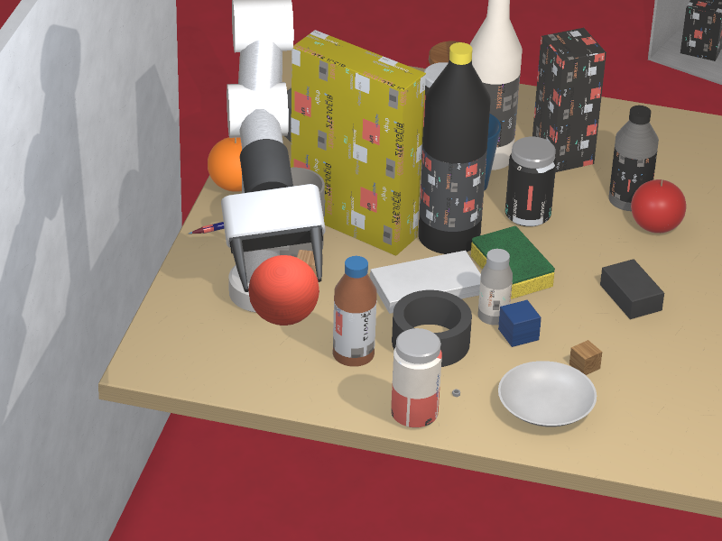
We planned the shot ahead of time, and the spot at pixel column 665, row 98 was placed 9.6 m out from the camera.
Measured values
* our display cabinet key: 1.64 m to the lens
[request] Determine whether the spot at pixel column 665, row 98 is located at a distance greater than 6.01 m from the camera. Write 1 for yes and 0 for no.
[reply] 1
